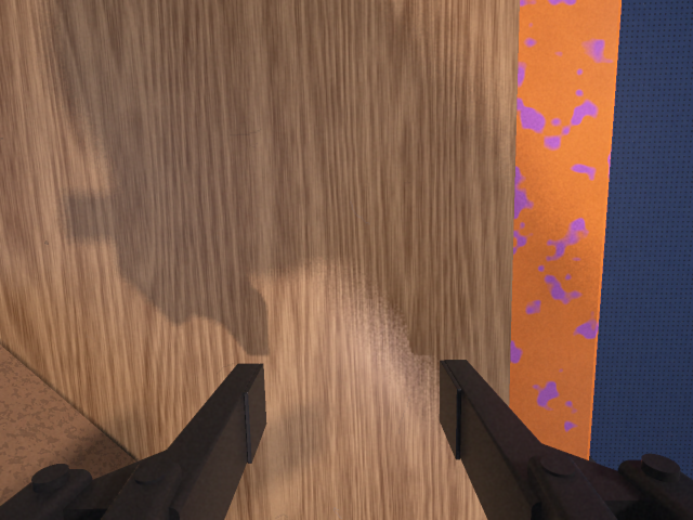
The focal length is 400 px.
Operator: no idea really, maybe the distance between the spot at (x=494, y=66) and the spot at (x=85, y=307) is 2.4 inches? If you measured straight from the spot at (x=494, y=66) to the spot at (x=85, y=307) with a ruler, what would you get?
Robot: ~6.2 inches
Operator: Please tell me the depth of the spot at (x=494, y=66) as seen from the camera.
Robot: ~4.9 inches
